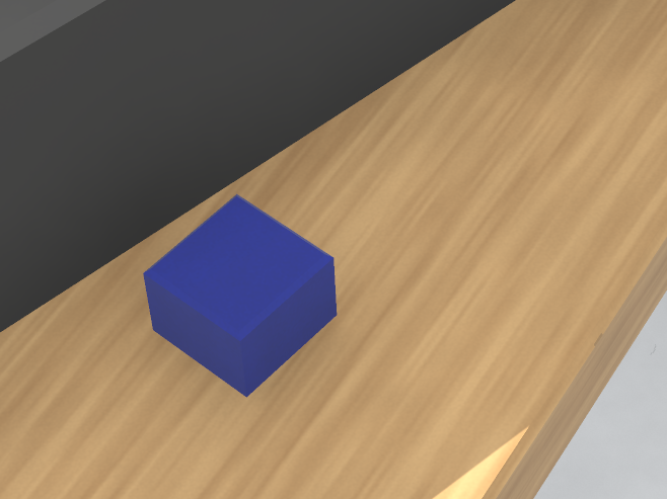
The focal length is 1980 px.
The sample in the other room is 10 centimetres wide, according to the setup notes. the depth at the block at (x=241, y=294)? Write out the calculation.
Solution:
Real size ≈ 3.7 cm
Edge pixels: (180, 349), (302, 237)
Size in pixels = √((302 − 180)² + (349 − 237)²) = 166 px
Depth = focal length × real size ÷ size in pixels = 1980 × 3.7 ÷ 166 = 44.1 cm
